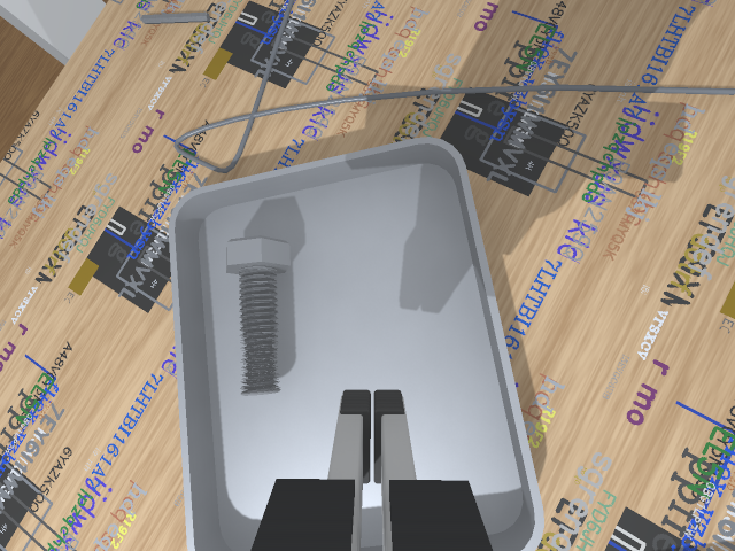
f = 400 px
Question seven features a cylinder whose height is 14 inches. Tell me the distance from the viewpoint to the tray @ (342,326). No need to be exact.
~8 inches.
